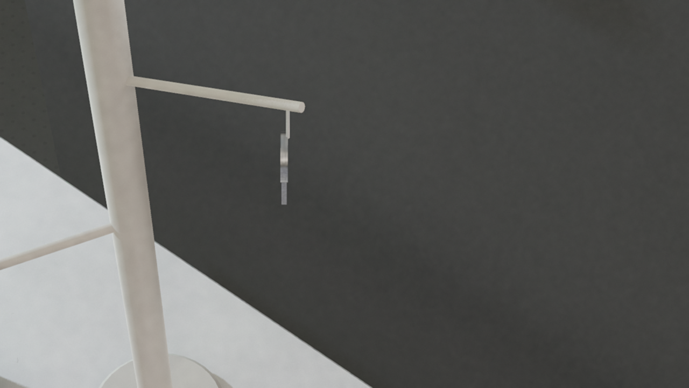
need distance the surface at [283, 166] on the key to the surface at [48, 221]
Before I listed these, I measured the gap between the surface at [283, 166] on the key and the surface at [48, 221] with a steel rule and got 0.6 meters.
0.6 meters
